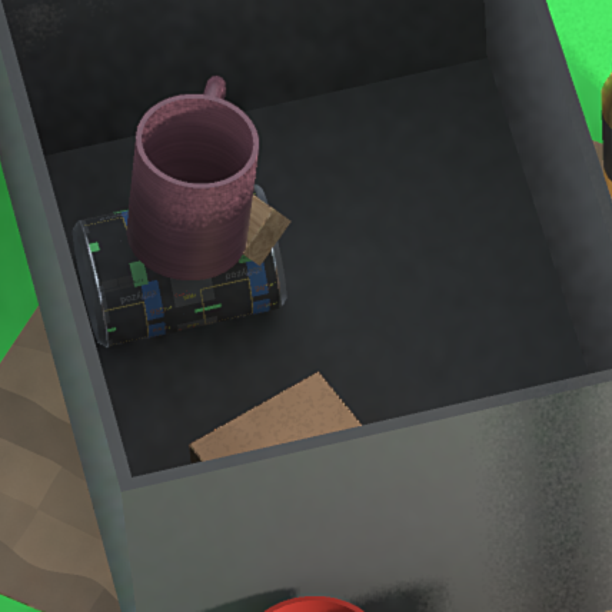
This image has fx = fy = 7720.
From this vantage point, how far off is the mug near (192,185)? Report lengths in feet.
13.9ft.
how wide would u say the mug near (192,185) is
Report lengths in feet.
0.2ft.
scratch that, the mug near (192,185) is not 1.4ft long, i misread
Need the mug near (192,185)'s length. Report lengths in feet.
0.3ft.
